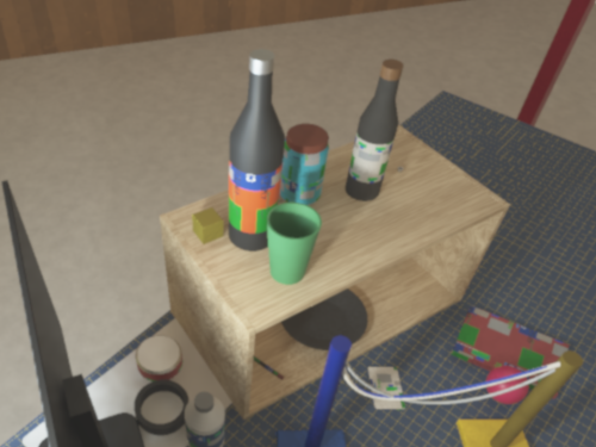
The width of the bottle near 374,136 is 0.058 metres.
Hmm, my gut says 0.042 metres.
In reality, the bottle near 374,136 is 0.058 metres wide.
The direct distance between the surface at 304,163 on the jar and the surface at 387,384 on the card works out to 0.434 metres.
